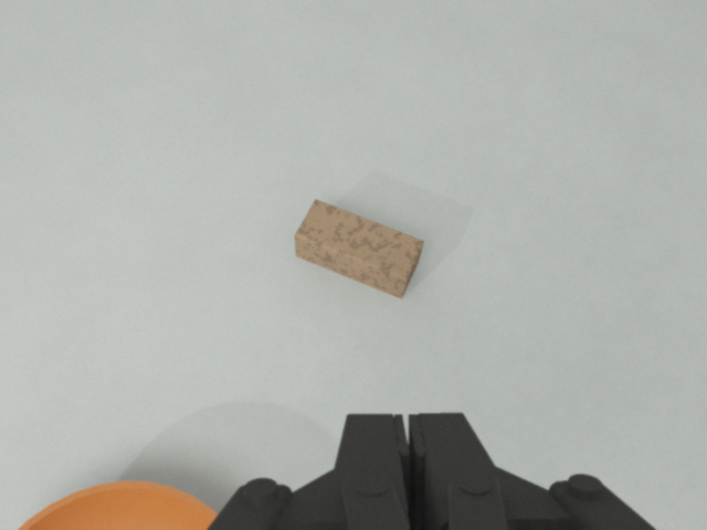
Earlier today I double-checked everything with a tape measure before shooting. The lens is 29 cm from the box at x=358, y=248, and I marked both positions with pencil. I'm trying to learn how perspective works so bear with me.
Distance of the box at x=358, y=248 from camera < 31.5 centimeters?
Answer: yes
